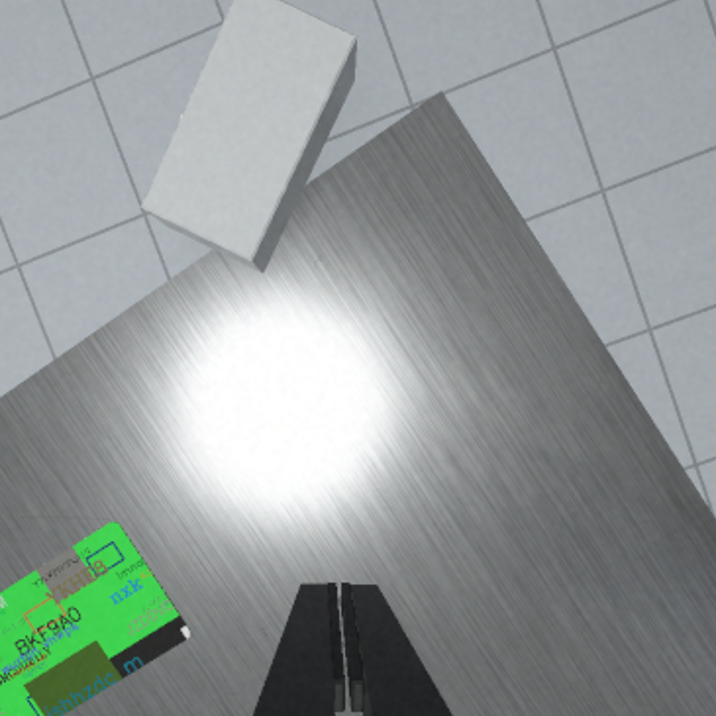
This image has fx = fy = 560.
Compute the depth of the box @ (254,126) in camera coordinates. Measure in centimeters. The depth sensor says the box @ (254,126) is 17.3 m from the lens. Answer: It looks closer to 17.3 cm, so I'd double-check that 17.3 m.
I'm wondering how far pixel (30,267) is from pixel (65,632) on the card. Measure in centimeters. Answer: Around 14.1 cm.
